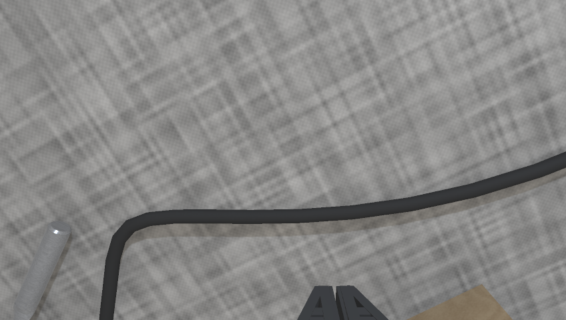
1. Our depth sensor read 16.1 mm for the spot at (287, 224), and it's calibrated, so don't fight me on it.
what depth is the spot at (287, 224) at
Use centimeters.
About 16.1 centimeters, going by the photo. Is 16.1 mm a typo?
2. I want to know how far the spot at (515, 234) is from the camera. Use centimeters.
16.3 centimeters
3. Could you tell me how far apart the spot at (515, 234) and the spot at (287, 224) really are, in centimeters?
9.3 centimeters
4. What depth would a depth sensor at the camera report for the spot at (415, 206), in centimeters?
15.4 centimeters
